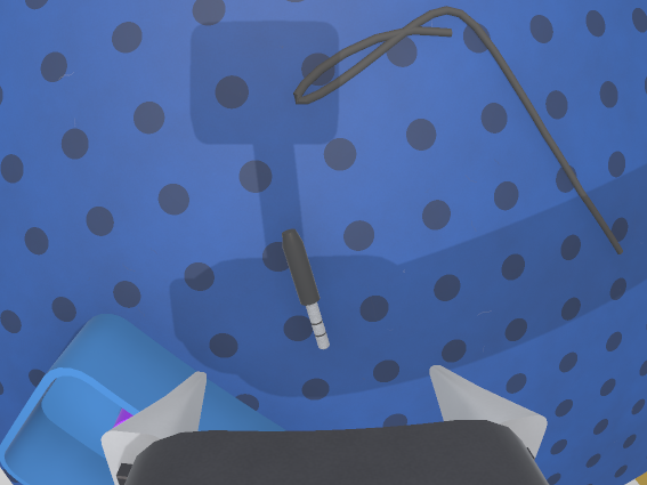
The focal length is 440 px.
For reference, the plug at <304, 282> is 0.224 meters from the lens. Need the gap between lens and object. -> From what you told me, 0.224 meters.
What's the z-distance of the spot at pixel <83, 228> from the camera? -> That's 0.214 meters.
